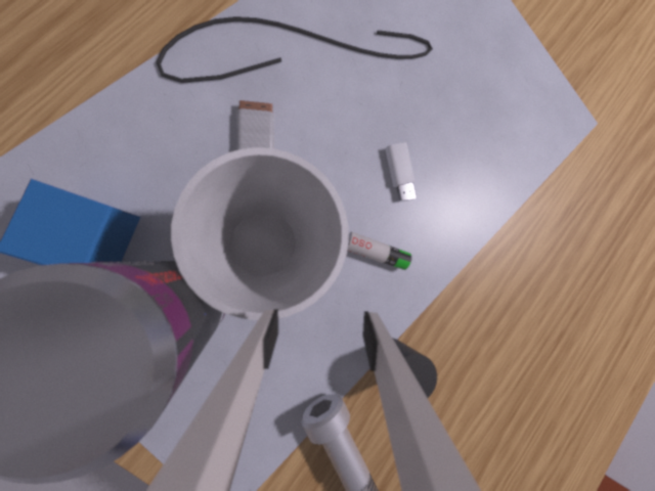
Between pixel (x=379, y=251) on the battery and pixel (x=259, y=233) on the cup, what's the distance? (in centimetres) 8.7
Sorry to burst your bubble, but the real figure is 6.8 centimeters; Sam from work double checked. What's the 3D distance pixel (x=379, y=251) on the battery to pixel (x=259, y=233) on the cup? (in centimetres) 6.8
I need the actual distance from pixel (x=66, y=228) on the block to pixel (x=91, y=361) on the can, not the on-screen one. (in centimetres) 9.3
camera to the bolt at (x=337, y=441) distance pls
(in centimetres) 15.1
